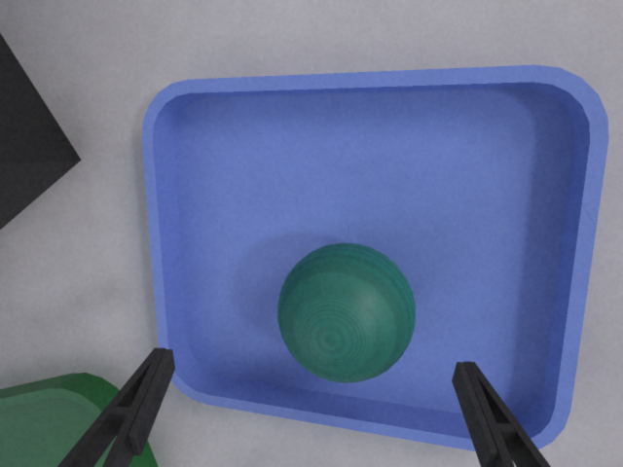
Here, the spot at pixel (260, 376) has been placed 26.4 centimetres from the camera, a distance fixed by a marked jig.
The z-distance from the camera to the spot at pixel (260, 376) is 26.4 centimetres.
